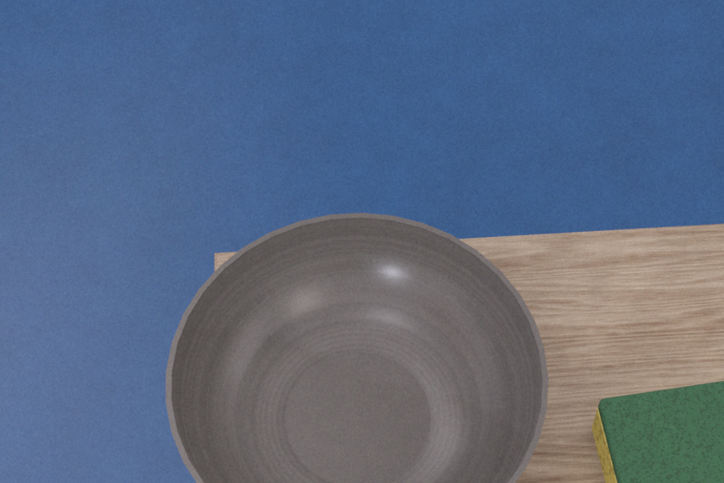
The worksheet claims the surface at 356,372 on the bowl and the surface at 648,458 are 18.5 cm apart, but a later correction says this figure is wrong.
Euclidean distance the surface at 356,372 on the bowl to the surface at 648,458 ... 16.4 cm
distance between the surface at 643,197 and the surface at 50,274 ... 69.3 cm
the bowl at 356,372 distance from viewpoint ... 81.2 cm
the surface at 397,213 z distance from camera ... 173.1 cm
